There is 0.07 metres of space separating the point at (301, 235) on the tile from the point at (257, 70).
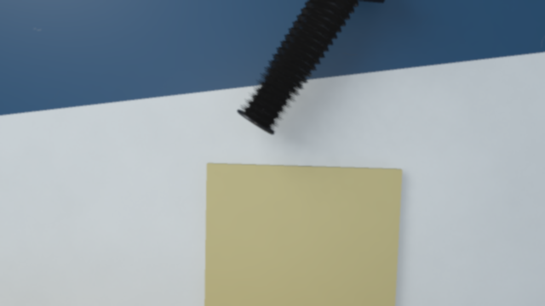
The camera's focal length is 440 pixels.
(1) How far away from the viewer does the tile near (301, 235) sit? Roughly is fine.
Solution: around 0.18 metres
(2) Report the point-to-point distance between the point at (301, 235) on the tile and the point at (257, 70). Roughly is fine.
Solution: 0.07 metres
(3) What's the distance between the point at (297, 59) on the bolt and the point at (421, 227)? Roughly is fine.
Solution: around 0.09 metres
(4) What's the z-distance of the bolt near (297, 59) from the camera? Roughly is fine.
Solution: around 0.16 metres
